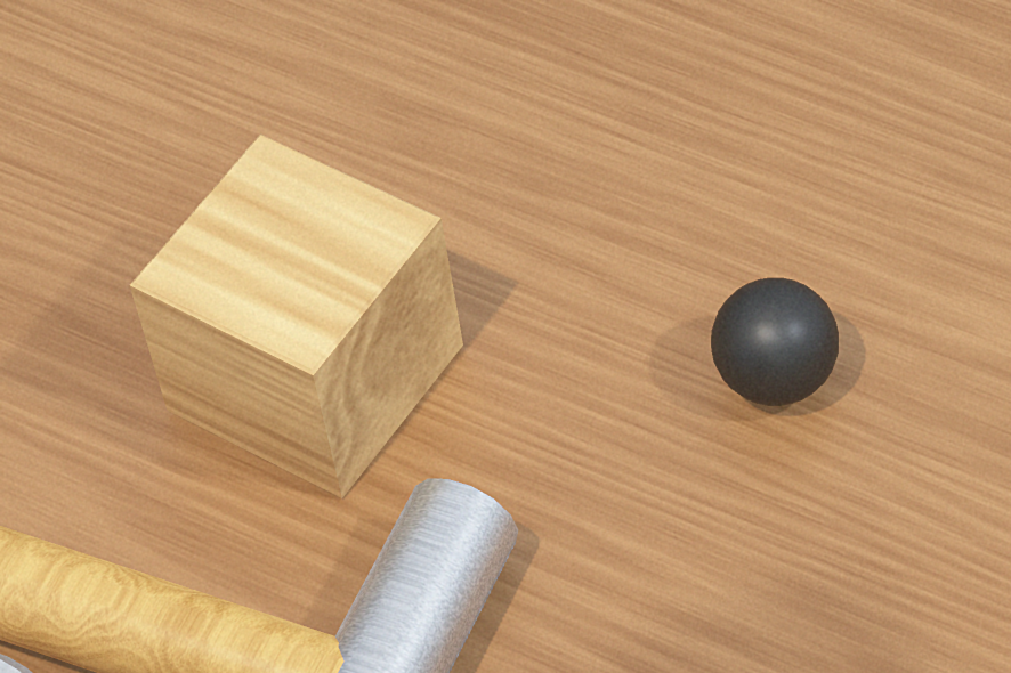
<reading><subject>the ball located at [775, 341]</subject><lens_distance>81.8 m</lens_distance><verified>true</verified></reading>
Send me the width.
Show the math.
81.8 m can't be right, so I'll go by the picture.
Depth ≈ 81.8 cm
Edges: (711, 341), (838, 341)
Apparent size = 838 − 711 = 127 px
Focal length ≈ 3440 px
Actual size = depth × apparent size / focal length = 81.8 × 127 / 3440 = 3.0 cm
